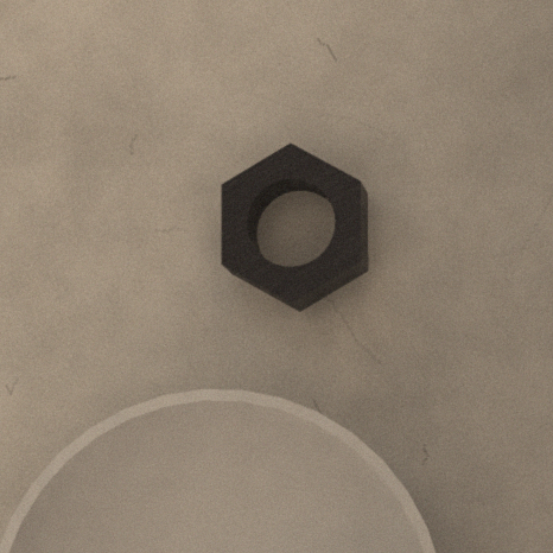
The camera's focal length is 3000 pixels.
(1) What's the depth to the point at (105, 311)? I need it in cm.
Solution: 84.5
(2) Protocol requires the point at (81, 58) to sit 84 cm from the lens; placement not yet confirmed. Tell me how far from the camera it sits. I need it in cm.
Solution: 85.6
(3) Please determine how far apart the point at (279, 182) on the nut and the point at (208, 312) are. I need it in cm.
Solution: 4.4
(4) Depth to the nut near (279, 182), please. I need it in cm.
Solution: 82.5
